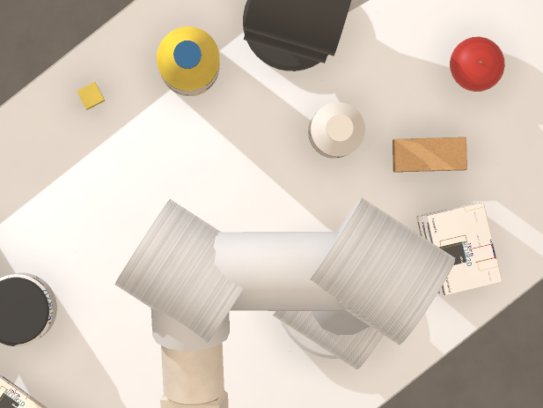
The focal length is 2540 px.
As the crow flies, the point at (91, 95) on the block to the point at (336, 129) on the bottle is 30 cm.
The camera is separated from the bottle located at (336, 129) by 282 cm.
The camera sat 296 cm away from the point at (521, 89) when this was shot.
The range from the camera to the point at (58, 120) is 295 cm.
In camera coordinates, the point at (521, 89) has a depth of 296 cm.
